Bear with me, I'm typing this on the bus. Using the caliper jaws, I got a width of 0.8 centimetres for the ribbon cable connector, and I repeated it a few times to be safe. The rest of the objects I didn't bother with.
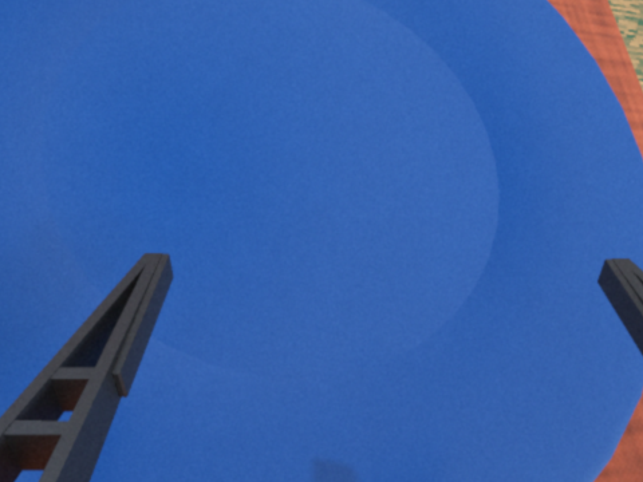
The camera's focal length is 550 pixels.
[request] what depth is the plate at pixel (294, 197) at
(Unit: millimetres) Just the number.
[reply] 156
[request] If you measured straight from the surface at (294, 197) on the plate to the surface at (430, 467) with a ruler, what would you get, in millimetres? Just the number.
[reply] 78
